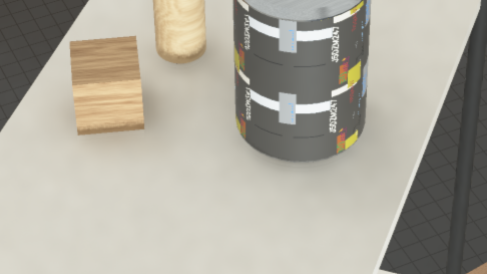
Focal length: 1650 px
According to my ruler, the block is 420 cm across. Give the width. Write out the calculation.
420 cm can't be right, so I'll go by the picture.
Depth ≈ 91.2 cm
Edge pixels: (72, 88), (140, 82)
Size in pixels = √((140 - 72)² + (88 - 82)²) = 68 px
True size = depth · size in pixels / focal length = 91.2 · 68 / 1650 = 3.8 cm
